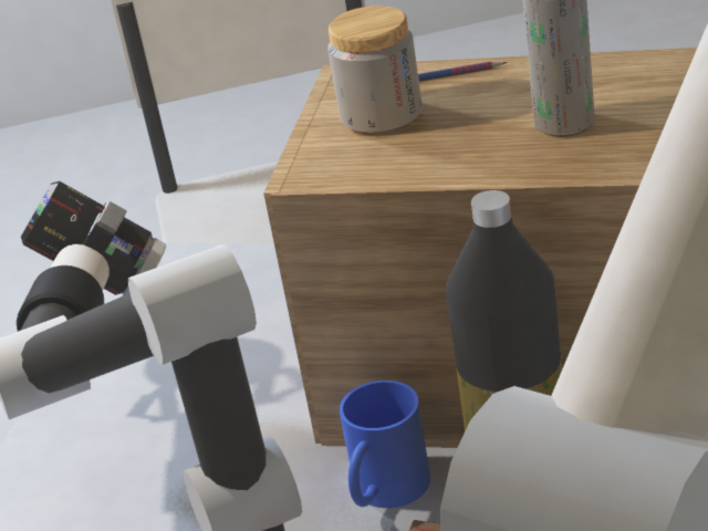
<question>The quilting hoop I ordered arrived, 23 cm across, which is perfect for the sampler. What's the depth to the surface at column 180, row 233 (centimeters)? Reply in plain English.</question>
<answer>Along the camera's viewing axis, the surface at column 180, row 233 is 252.4 cm out.</answer>
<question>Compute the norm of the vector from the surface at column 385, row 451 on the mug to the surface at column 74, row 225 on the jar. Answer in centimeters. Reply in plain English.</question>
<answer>The segment joining the surface at column 385, row 451 on the mug and the surface at column 74, row 225 on the jar has a length of 38.3 cm.</answer>
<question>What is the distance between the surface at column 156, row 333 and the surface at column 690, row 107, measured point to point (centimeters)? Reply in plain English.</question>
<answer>Straight-line distance, the surface at column 156, row 333 to the surface at column 690, row 107: 44 cm.</answer>
